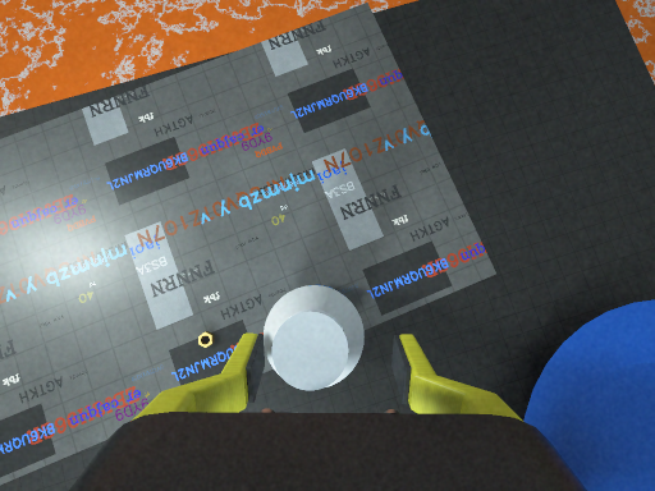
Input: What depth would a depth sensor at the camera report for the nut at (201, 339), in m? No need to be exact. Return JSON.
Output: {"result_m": 0.23}
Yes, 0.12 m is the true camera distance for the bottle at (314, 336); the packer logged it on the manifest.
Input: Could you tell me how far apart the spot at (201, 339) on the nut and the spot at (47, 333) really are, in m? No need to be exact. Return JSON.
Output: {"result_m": 0.11}
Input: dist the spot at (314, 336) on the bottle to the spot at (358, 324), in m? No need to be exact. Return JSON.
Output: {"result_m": 0.04}
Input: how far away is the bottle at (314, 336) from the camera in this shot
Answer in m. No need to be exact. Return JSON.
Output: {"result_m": 0.12}
